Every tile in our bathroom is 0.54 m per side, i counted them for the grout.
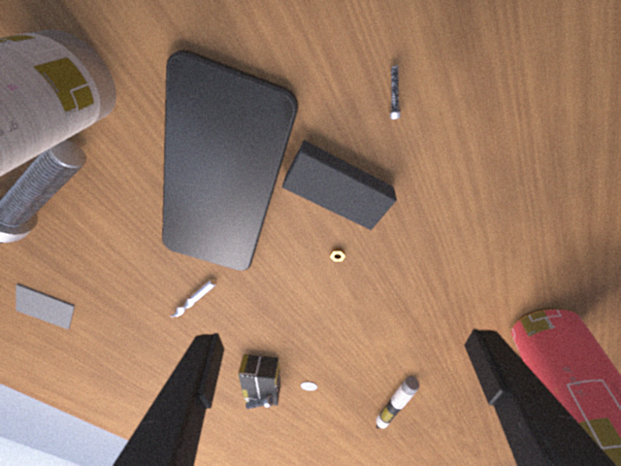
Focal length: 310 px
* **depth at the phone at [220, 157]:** 0.19 m
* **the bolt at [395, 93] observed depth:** 0.16 m
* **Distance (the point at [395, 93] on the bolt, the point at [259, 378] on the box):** 0.3 m
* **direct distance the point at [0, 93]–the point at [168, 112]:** 0.07 m
